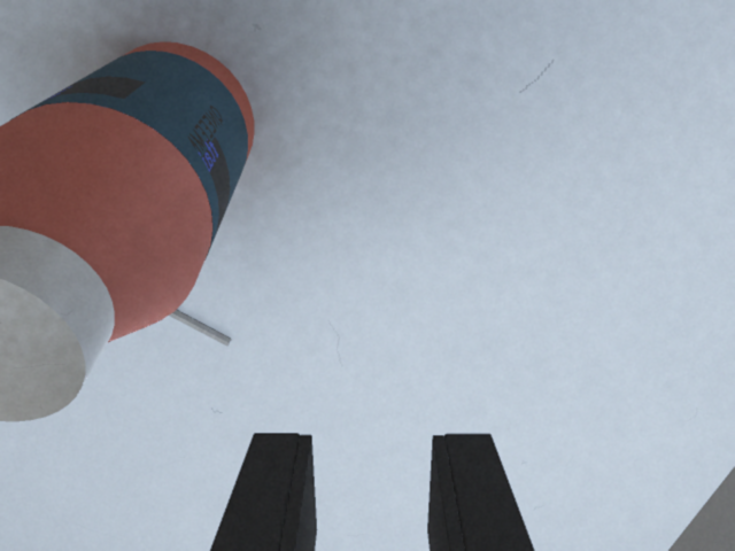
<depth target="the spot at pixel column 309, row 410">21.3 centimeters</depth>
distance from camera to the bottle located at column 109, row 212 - 8.1 centimeters
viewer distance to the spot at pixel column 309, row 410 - 21.3 centimeters
